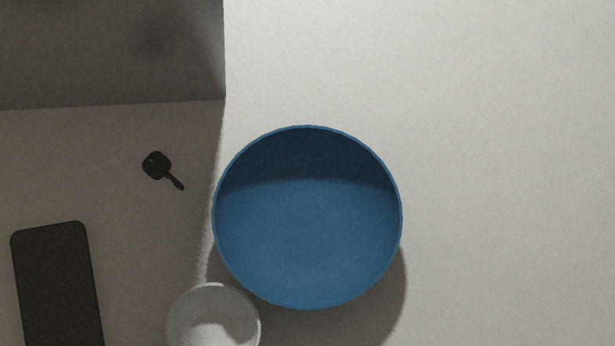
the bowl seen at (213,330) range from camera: 1.76 m
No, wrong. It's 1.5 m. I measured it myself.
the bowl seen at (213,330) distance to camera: 1.5 m
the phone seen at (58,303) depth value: 1.5 m
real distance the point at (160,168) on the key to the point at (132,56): 0.14 m
